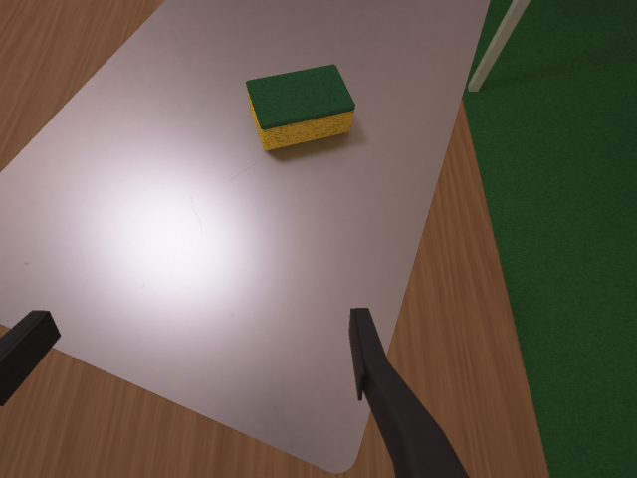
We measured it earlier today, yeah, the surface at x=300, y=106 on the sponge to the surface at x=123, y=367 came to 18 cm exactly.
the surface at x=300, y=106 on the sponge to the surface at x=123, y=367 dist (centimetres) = 18
